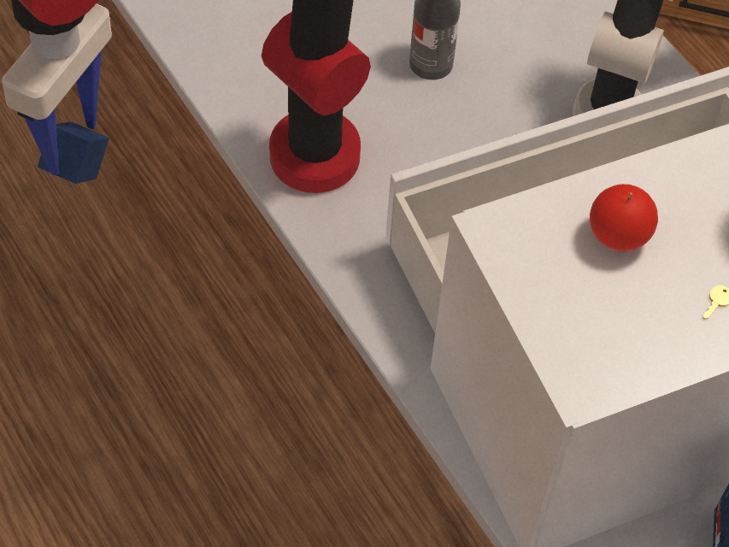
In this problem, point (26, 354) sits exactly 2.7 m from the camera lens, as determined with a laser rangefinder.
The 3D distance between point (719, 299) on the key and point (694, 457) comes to 0.2 m.
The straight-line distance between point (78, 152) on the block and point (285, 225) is 0.4 m.
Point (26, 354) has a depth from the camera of 2.7 m.
